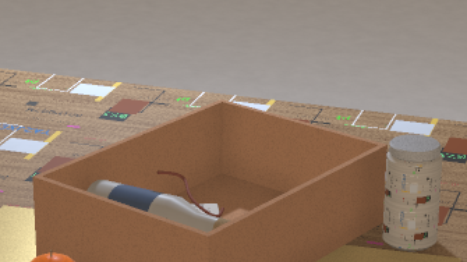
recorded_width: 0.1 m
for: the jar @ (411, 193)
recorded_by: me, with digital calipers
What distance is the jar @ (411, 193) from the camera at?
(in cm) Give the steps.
Actual size = 10.0 cm, as given
Edge pixels: (386, 191), (440, 194)
Apparent size = sqrt((440 - 386)^2 + (194 - 191)^2) = 54 px
Focal length ≈ 1490 px
Depth = focal length * actual size / apparent size = 1490 * 10.0 / 54 = 275.9 cm
